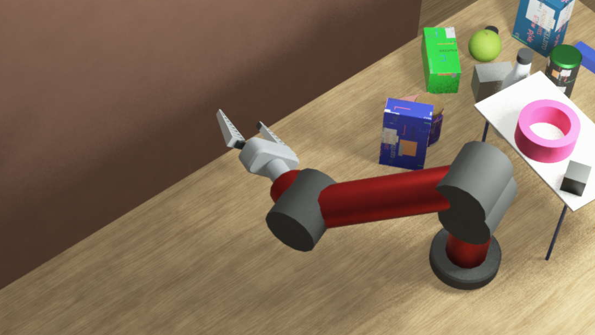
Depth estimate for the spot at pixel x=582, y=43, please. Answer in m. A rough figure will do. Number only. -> 2.3
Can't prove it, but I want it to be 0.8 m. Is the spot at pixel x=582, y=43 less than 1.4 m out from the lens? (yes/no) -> no
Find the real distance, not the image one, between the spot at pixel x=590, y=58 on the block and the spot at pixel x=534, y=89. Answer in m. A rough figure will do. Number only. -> 0.4
